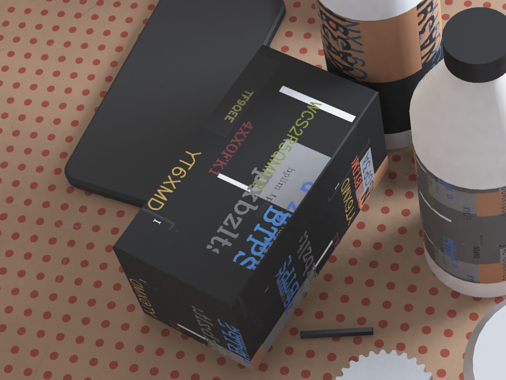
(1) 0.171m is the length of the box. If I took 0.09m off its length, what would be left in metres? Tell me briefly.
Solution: Going by the figure you gave, it's 0.081m.
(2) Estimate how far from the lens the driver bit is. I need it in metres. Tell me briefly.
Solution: The depth at the driver bit is 0.78m.
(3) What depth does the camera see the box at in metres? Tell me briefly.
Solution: The box sits 0.745m from the camera.
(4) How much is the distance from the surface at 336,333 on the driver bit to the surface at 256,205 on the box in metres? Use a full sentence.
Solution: The vector from the surface at 336,333 on the driver bit to the surface at 256,205 on the box has a length of 0.092m.
